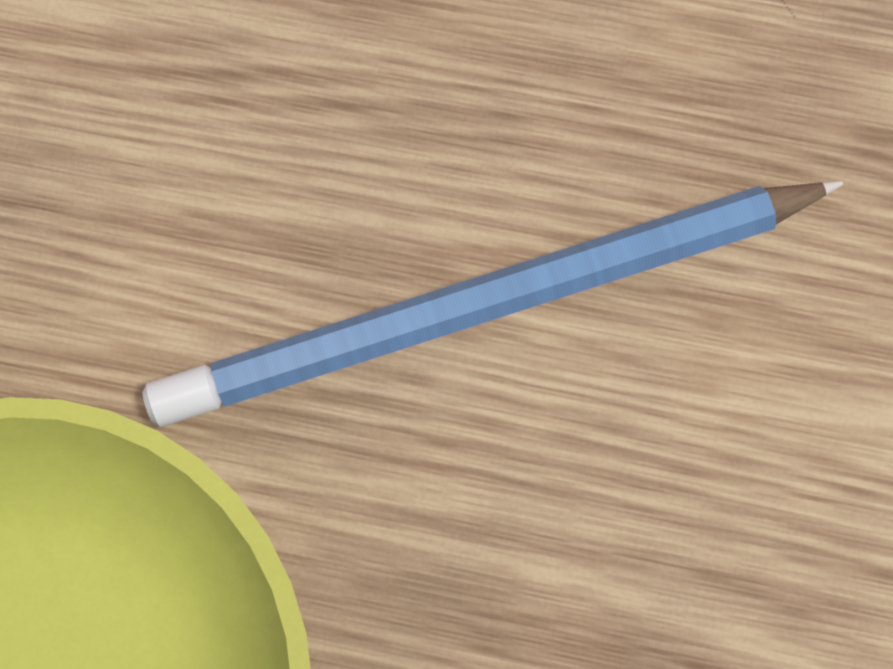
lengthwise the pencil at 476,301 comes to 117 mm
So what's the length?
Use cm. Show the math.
Physical span = 11.7 cm (given)
So the length is 11.7 cm.
